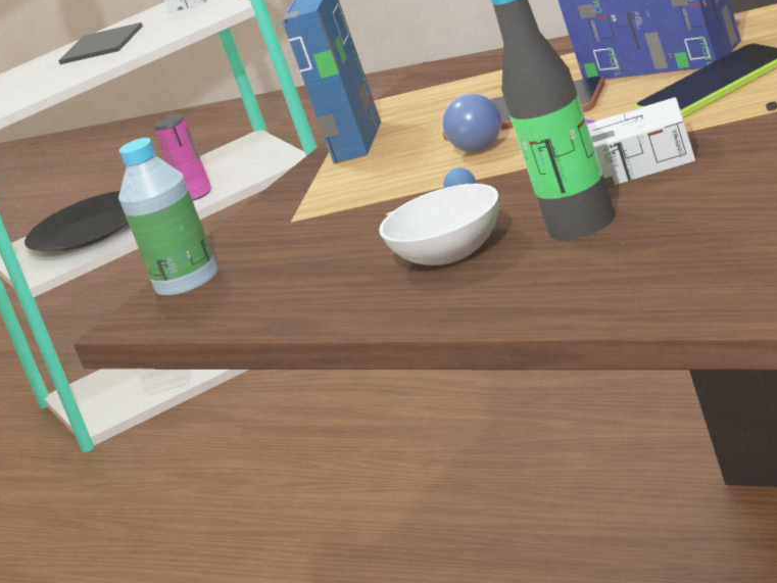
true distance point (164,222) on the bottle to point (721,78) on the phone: 0.54 metres
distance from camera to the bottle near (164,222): 2.31 metres
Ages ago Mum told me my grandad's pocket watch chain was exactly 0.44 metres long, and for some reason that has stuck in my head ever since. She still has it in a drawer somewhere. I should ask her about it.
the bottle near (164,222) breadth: 0.06 metres
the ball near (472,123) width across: 0.06 metres
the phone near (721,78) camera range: 2.37 metres
